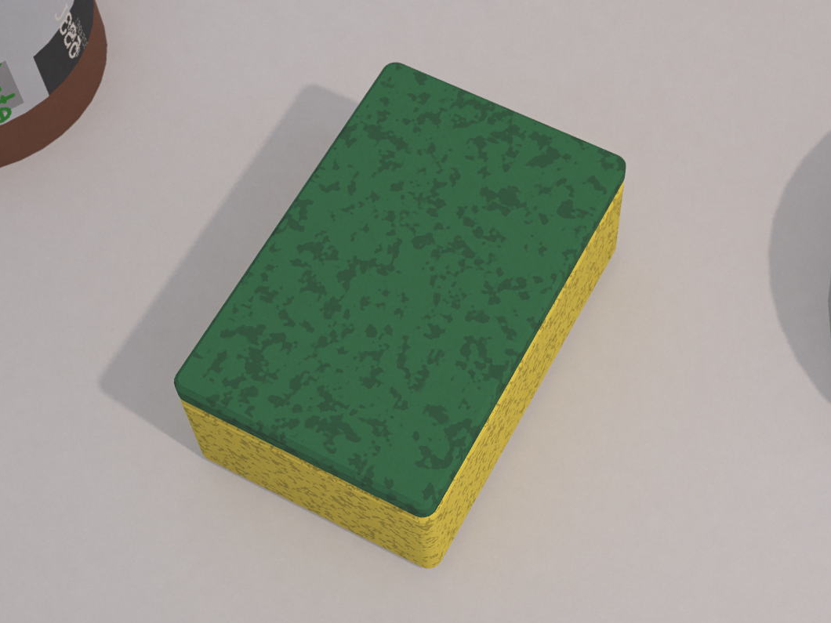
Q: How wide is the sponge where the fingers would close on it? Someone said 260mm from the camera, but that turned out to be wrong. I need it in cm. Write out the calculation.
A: Distance from the camera ~ 33.1 cm
Edges: (274, 229), (541, 379)
Span in the image = sqrt((541 - 274)**2 + (379 - 229)**2) = 306 px
Focal length ~ 1620 px
Actual span = distance from the camera * span in the image / focal length = 33.1 * 306 / 1620 = 6.3 cm
